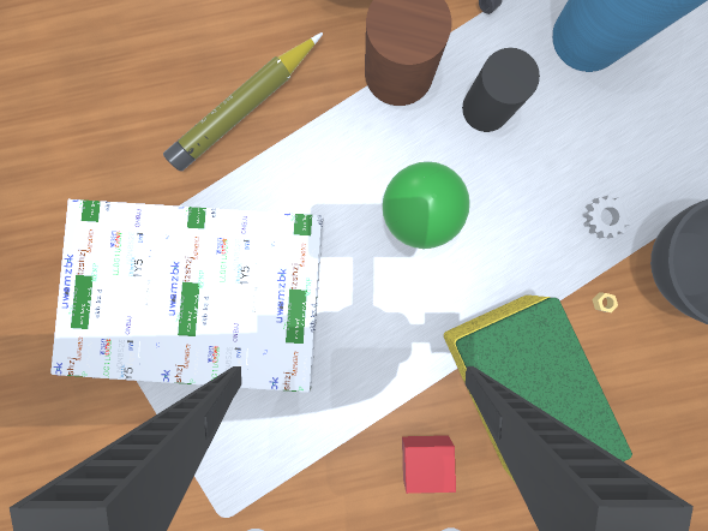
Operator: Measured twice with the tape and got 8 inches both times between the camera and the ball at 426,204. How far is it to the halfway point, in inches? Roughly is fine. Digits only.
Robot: 4
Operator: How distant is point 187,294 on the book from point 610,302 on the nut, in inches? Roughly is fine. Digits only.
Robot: 12
